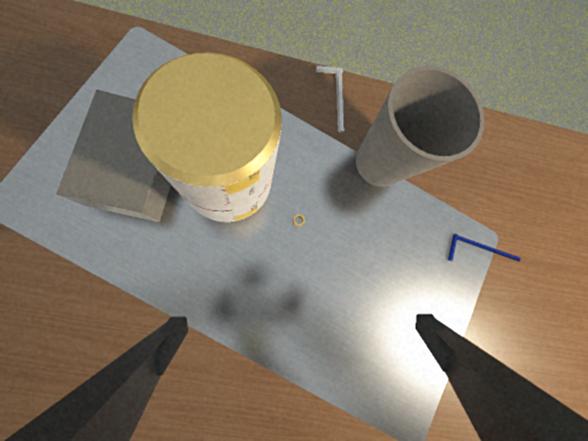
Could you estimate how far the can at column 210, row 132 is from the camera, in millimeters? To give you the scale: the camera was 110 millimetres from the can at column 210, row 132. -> 110 millimetres.
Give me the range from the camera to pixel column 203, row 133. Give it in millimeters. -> 110 millimetres.
